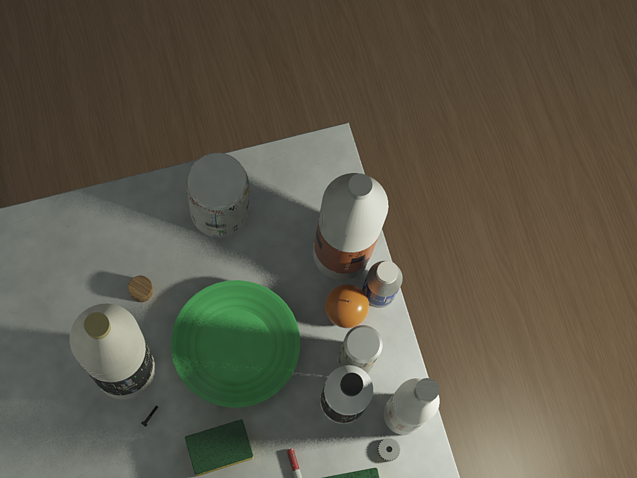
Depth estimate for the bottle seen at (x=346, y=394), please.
1.5 metres

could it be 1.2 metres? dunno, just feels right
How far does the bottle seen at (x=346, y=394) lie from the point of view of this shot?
1.5 metres

